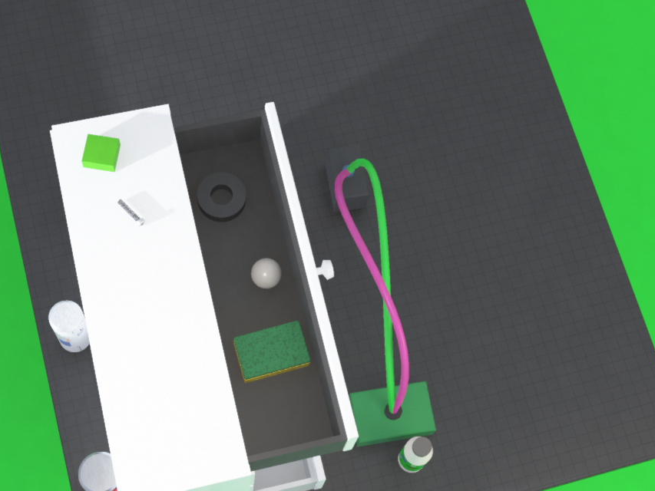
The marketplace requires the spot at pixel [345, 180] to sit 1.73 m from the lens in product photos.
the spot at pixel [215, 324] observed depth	1.58 m
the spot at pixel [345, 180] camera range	2.1 m
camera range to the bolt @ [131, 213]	1.61 m
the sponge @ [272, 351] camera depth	1.66 m
